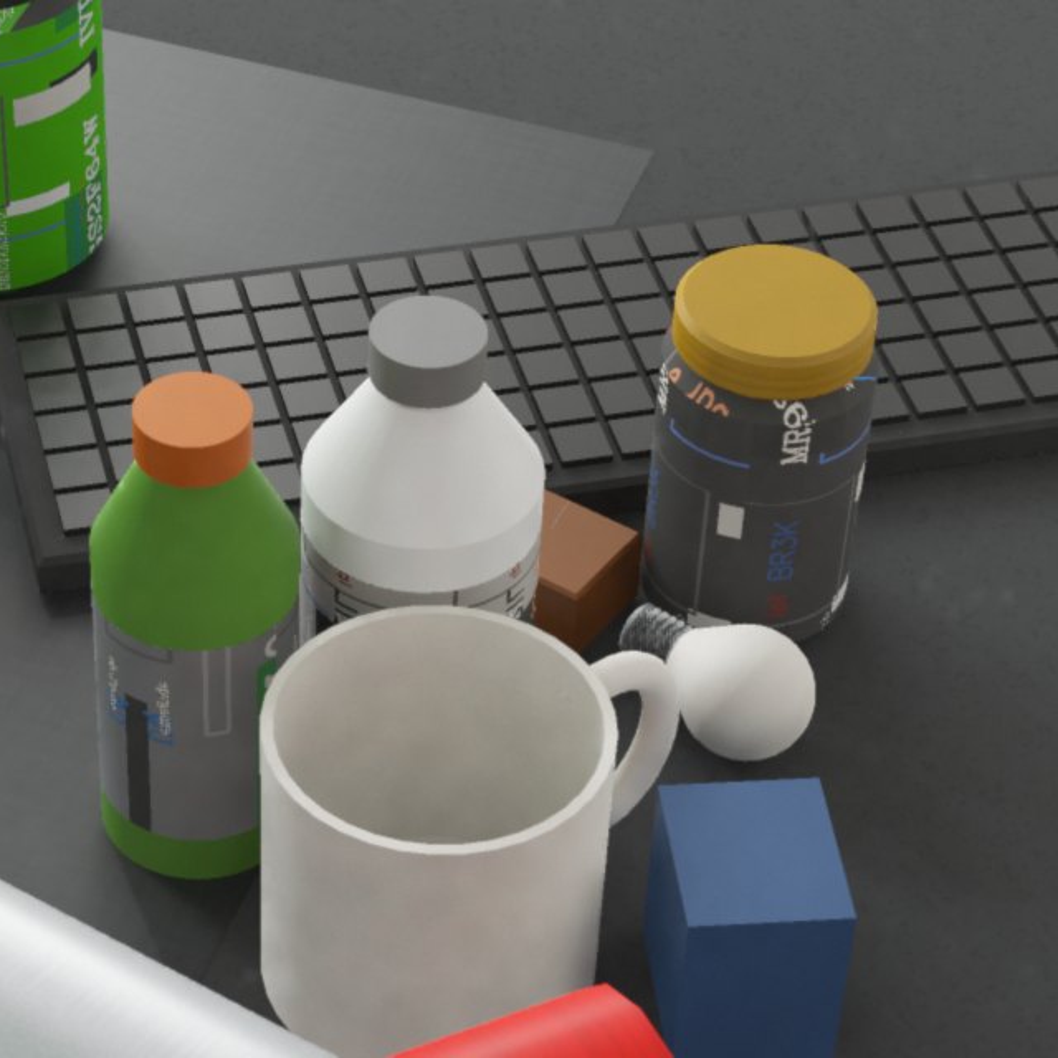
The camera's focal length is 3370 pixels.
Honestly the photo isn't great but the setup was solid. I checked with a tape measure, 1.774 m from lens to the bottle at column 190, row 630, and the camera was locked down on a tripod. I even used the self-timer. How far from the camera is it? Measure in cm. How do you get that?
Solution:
Depth = 177.4 cm (from the question)
Answer: 177.4 cm
